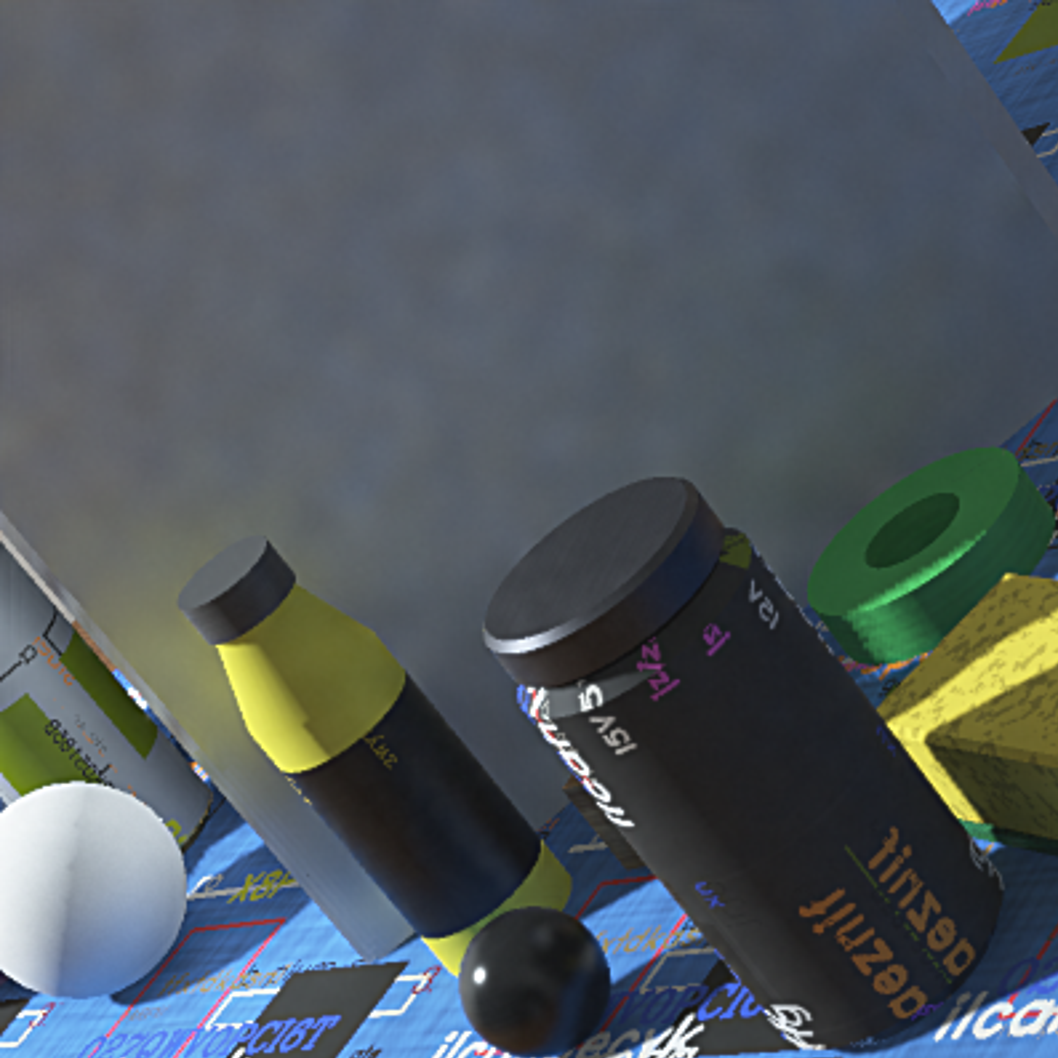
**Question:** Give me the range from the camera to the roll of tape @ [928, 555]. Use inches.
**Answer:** 46 inches

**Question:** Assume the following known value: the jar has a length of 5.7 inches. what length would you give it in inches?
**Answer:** 5.7 inches

